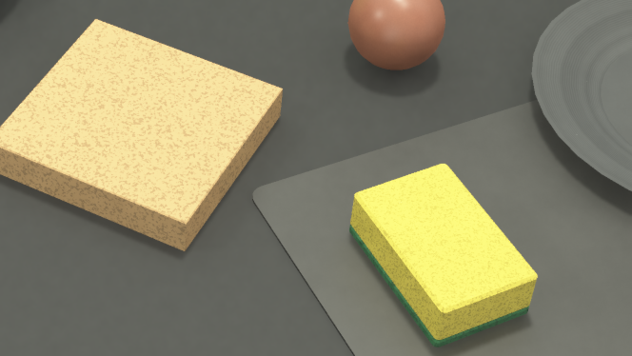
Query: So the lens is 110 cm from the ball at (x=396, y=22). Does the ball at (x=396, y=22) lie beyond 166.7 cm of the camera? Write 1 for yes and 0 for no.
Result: 0
